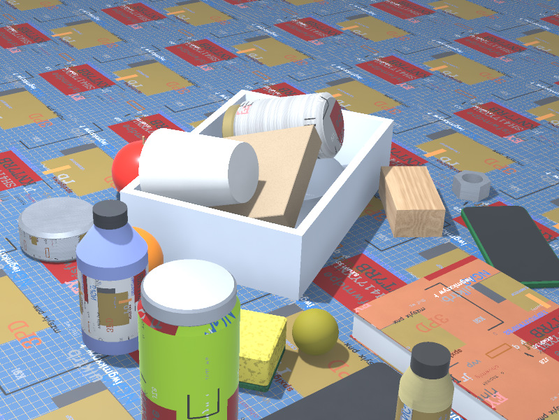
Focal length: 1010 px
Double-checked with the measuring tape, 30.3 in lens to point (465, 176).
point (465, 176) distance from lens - 30.3 in
